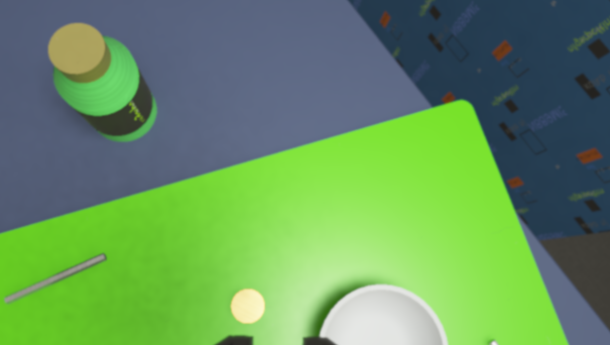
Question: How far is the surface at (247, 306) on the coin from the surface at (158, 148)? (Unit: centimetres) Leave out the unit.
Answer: 13.2

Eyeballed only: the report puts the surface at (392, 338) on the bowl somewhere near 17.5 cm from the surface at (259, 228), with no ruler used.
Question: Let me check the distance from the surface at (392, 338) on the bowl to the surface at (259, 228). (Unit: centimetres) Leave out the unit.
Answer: 12.1

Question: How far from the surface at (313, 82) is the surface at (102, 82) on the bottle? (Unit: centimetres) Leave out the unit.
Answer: 16.3

